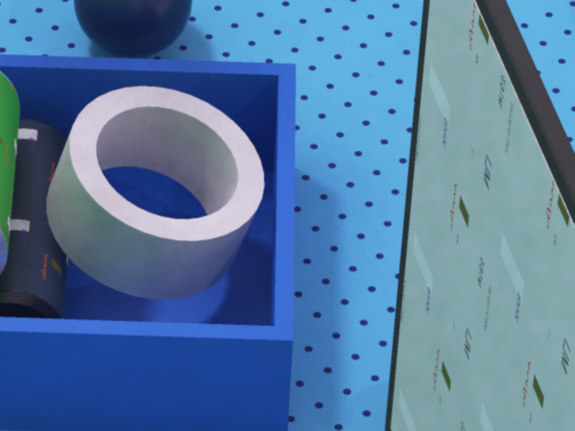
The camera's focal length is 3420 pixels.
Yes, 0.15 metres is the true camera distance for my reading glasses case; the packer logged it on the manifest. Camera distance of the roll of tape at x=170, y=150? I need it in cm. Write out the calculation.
True size ≈ 10.2 cm
Opposite edges: (63, 151), (244, 234)
Apparent size = sqrt((244 - 63)^2 + (234 - 151)^2) = 199 px
Distance from the camera = focal length * true size / apparent size = 3420 * 10.2 / 199 = 175.3 cm
